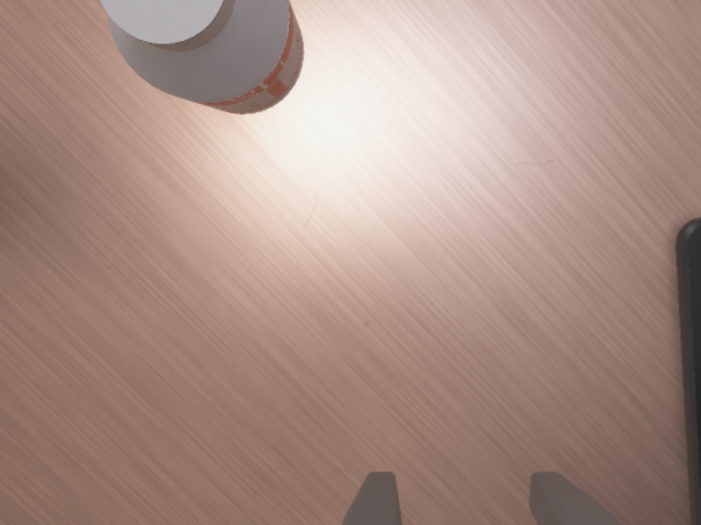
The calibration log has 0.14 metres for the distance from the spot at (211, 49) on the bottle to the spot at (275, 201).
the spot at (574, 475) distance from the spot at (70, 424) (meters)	0.277
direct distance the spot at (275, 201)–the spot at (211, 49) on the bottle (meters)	0.14
